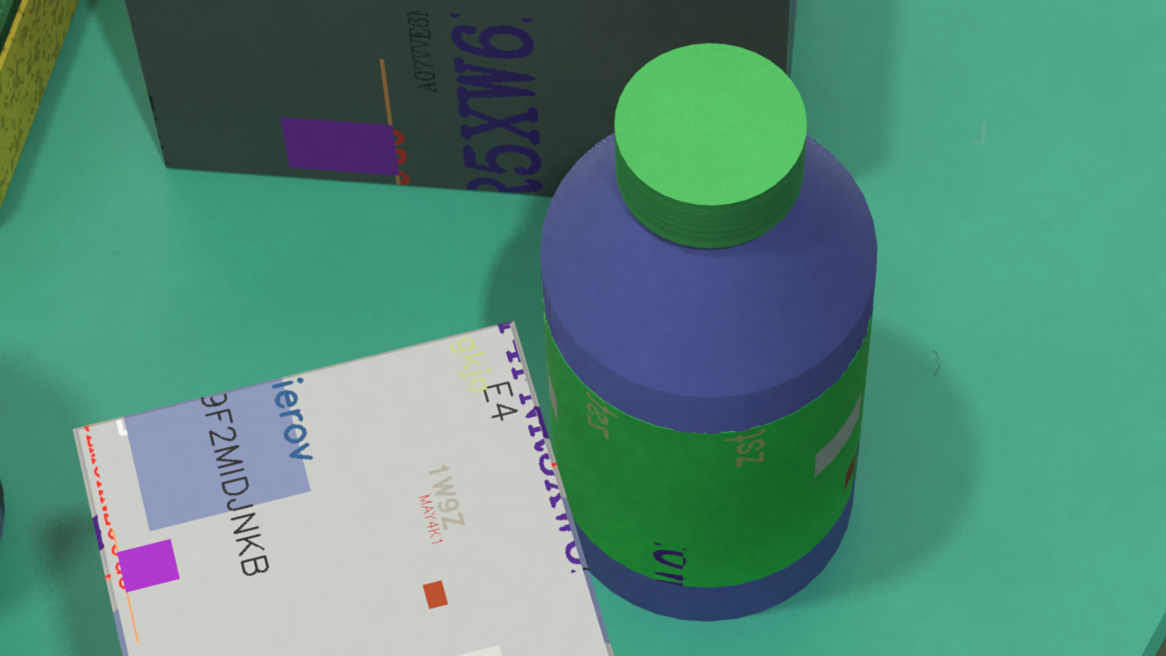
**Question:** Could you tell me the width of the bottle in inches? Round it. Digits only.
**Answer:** 2

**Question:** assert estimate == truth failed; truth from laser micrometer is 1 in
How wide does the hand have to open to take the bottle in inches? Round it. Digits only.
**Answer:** 1

